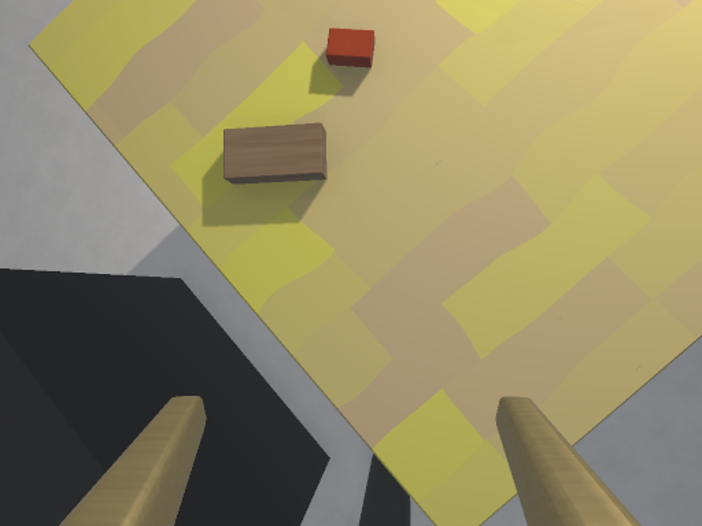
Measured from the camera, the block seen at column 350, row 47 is 35.3 cm away.
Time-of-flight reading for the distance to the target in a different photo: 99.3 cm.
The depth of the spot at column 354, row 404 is 35.3 cm.
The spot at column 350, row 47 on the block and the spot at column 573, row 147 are 19.3 cm apart.
